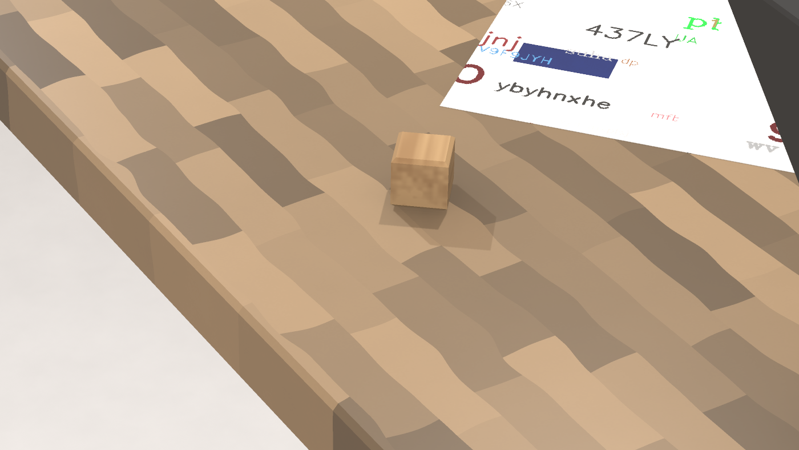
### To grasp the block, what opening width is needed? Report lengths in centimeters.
around 2.1 centimeters

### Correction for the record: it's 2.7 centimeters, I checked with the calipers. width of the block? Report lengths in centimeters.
2.7 centimeters

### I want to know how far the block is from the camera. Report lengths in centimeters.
around 96.3 centimeters

